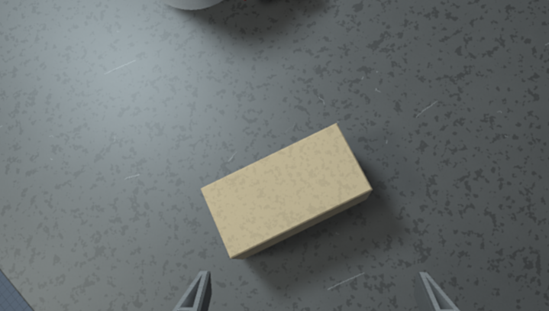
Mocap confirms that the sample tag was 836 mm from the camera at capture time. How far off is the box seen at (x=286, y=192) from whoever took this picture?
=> 282 mm
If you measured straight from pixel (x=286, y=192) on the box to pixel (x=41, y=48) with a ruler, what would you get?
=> 243 mm
